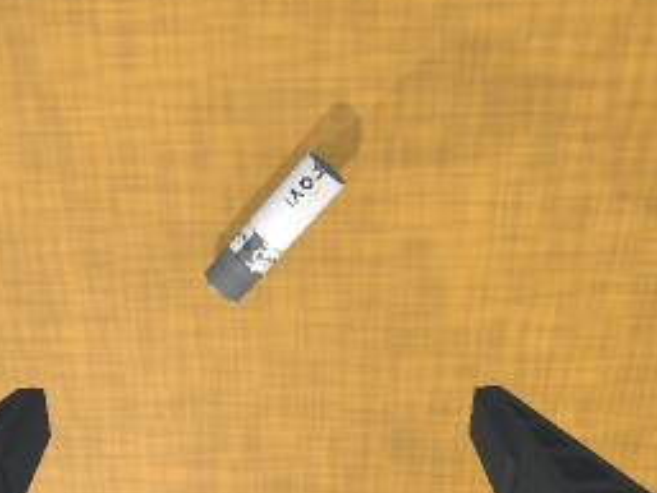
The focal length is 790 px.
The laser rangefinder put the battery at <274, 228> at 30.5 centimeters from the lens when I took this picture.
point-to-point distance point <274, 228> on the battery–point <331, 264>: 3.6 centimeters
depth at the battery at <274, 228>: 30.5 centimeters
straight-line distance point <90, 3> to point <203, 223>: 9.2 centimeters
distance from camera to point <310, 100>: 30.8 centimeters
